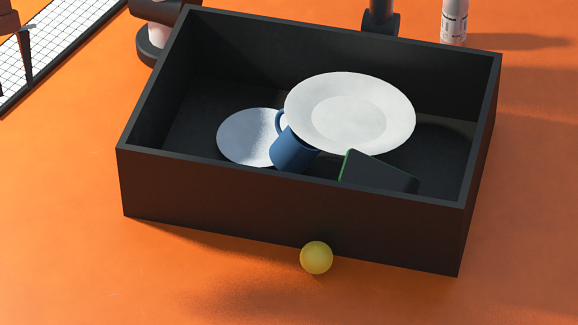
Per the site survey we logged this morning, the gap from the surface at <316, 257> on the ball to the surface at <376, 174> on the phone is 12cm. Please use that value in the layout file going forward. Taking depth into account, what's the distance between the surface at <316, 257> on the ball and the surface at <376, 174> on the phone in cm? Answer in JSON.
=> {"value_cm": 12}
